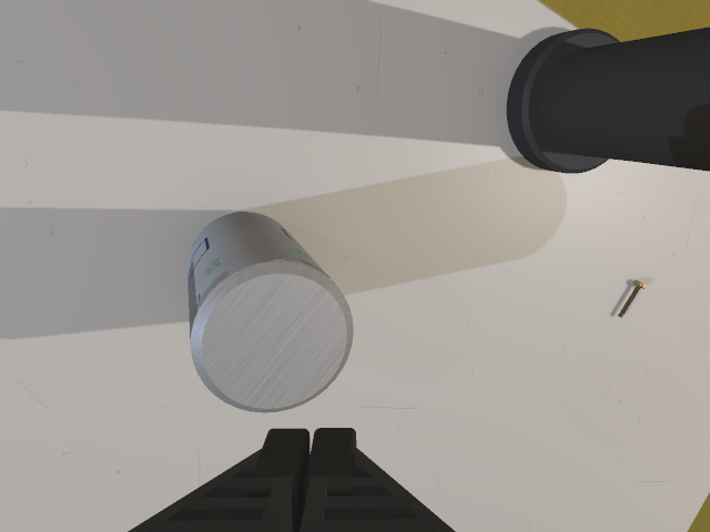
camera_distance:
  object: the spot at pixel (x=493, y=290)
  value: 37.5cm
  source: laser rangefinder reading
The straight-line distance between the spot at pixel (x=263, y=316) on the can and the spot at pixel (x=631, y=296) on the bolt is 31.8cm.
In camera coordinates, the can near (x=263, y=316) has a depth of 20.4cm.
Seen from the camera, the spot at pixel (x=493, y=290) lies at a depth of 37.5cm.
